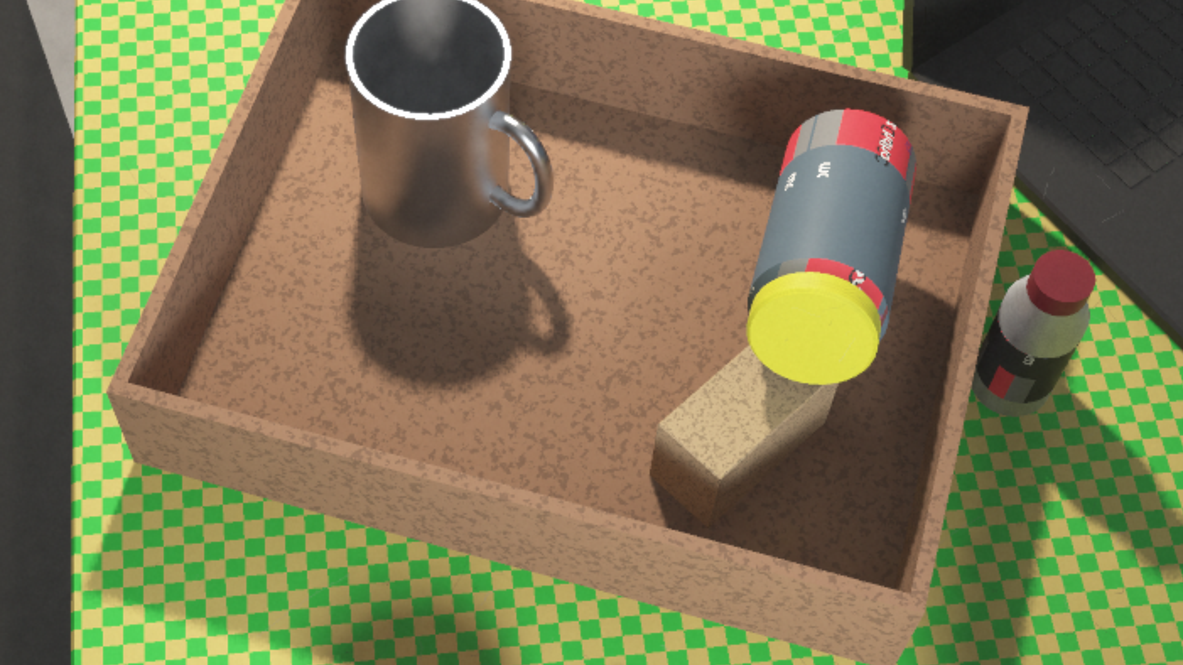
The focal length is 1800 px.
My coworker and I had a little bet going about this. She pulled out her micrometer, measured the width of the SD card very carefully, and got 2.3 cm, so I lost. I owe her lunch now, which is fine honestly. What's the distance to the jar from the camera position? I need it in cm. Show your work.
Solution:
Real span: about 6.6 cm
Edge pixels: (766, 230), (899, 263)
Apparent span = sqrt((899 - 766)^2 + (263 - 230)^2) = 137 px
Distance = focal length * real span / apparent span = 1800 * 6.6 / 137 = 86.7 cm
